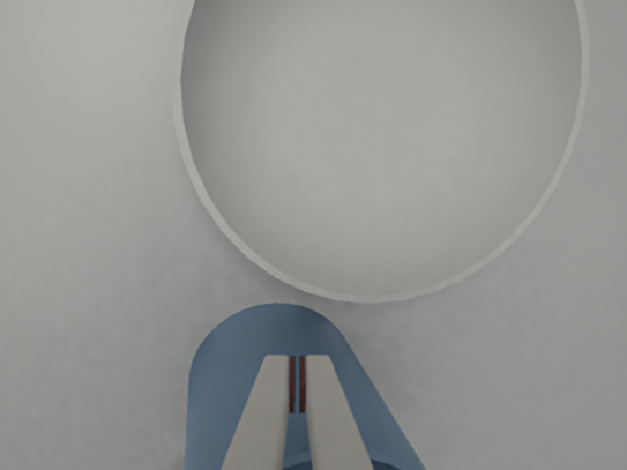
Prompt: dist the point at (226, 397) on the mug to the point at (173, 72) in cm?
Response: 10.9

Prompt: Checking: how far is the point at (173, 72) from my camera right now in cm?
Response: 14.7

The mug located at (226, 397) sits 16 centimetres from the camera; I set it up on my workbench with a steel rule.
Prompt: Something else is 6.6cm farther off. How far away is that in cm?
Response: 22.6

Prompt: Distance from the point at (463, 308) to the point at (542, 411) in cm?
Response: 9.1

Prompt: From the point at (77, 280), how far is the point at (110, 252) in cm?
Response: 1.9

